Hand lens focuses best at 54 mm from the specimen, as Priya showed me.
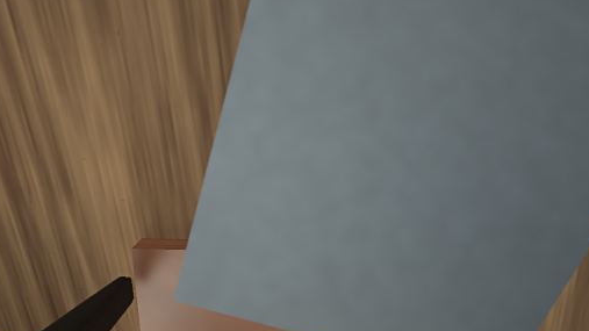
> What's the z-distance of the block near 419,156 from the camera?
40 mm
